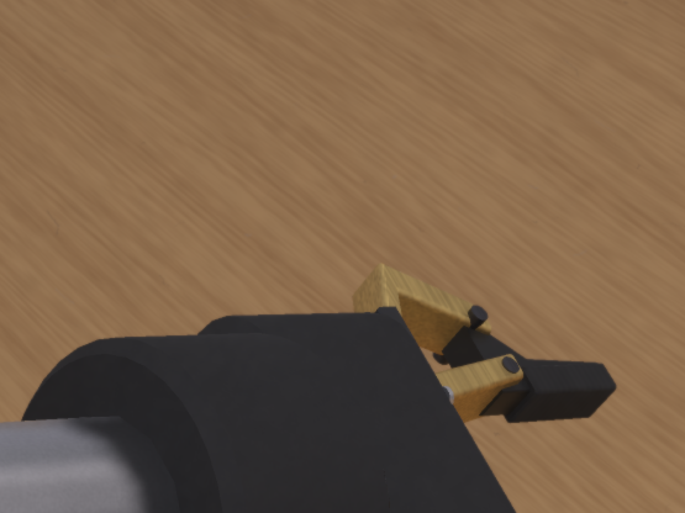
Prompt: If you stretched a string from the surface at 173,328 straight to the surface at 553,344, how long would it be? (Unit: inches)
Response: About 7.4 inches, straight-line.

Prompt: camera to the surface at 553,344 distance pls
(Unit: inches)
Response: The camera is 48.3 inches from the surface at 553,344.

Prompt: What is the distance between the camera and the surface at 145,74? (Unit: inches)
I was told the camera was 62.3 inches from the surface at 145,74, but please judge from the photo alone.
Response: The depth is 58.5 inches.

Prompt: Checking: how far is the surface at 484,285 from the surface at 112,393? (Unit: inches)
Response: Around 32.4 inches, point to point.

